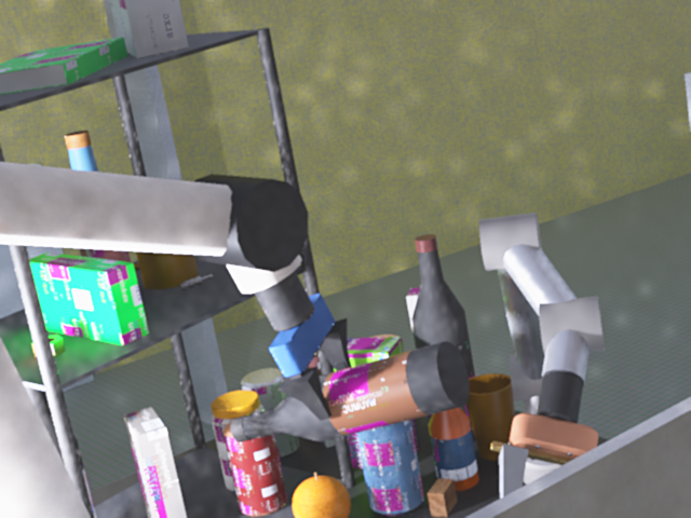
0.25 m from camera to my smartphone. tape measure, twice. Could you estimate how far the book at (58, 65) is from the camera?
Roughly 1.51 m

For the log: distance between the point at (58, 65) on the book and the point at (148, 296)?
Roughly 0.39 m

